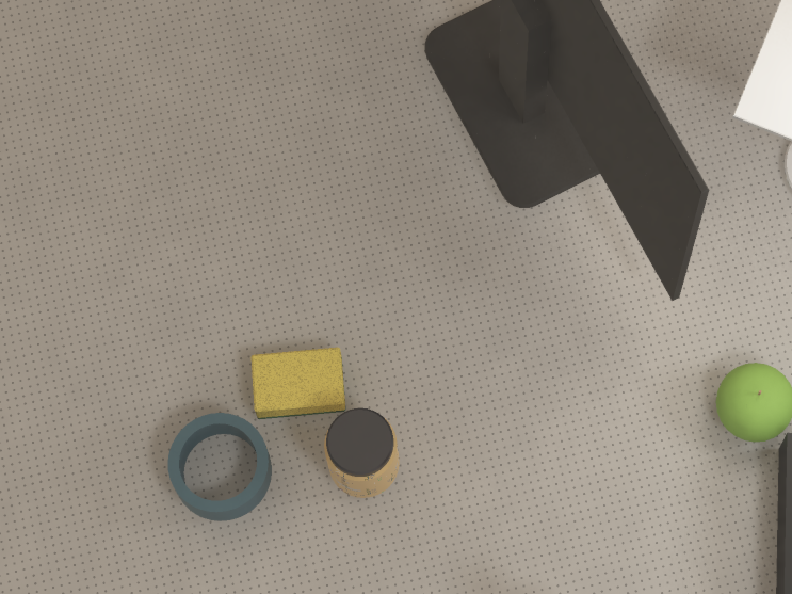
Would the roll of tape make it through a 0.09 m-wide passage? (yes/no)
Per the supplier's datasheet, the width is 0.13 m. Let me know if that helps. No
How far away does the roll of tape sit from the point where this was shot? 3.54 m
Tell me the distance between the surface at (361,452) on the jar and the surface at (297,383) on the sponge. 0.18 m
